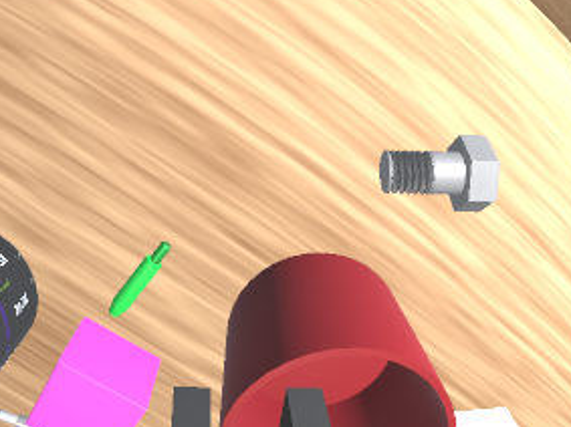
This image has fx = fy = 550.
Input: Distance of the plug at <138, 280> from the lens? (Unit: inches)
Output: around 10 inches
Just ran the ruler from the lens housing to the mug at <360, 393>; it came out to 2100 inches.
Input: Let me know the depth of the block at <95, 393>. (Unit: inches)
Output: around 9 inches
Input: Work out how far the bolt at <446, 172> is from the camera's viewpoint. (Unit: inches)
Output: around 9.2 inches
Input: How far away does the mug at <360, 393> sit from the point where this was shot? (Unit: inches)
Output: I think there's been a mix-up: it looks like 11.2 inches, not 2100 inches.
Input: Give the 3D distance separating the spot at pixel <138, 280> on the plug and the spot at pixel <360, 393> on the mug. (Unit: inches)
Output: around 5.3 inches
